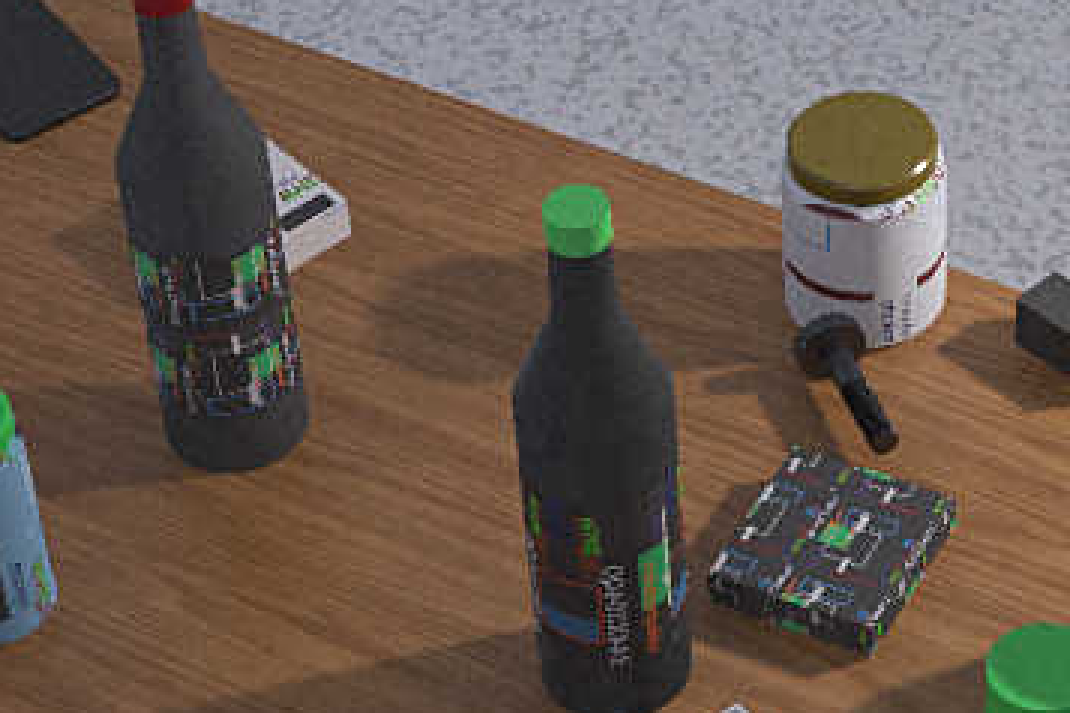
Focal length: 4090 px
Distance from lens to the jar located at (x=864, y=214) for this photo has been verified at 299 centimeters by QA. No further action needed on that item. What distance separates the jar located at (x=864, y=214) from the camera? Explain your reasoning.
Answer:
Distance = 299.0 cm (given)
Answer: 299.0 cm
